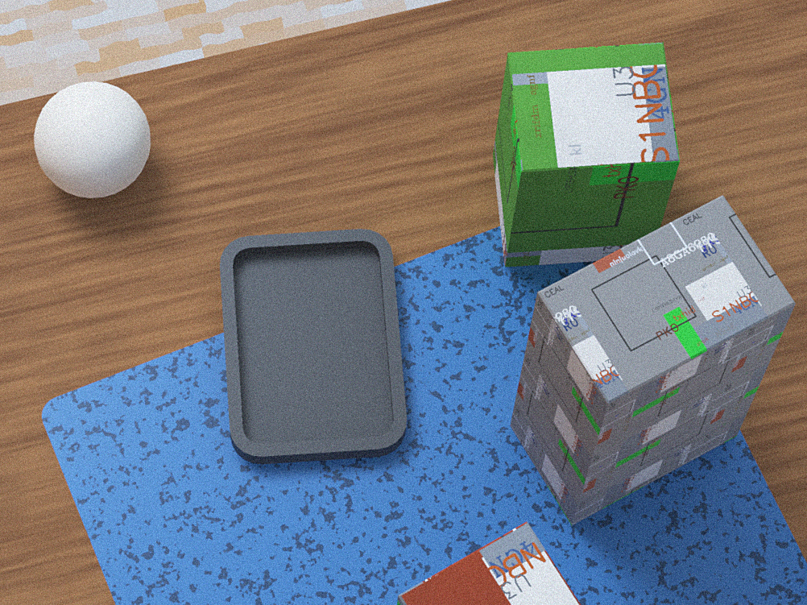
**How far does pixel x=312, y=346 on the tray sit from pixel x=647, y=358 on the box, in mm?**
Roughly 229 millimeters.

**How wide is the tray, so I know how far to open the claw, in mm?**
Roughly 84 millimeters.

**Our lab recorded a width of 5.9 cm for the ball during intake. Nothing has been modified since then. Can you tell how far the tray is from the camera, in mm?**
Roughly 1396 millimeters.

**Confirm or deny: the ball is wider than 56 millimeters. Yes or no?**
Yes.

